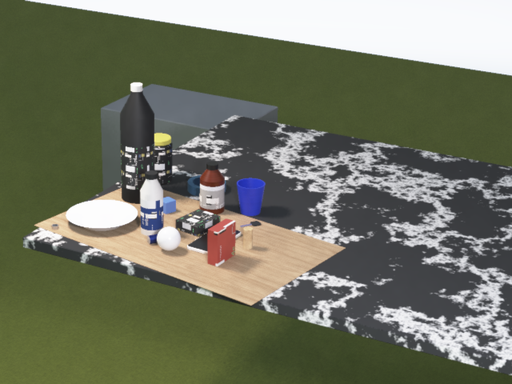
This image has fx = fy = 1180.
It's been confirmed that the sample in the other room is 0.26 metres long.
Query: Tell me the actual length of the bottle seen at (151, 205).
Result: Maybe 0.16 metres.
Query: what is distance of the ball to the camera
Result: Depth: 2.78 metres.
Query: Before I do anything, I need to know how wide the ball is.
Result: Looks like 0.05 metres.
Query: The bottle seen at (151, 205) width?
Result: I'd estimate 0.05 metres.
